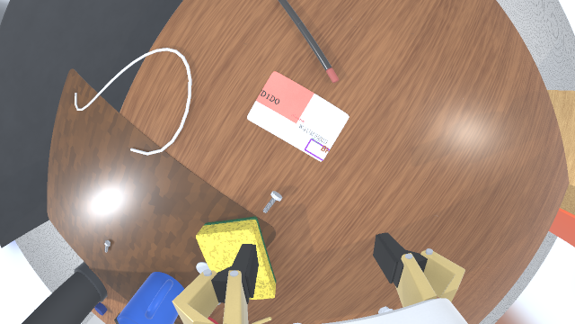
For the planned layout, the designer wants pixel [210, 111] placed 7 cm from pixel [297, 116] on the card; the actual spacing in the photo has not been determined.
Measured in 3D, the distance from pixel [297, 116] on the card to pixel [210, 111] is 8.7 cm.
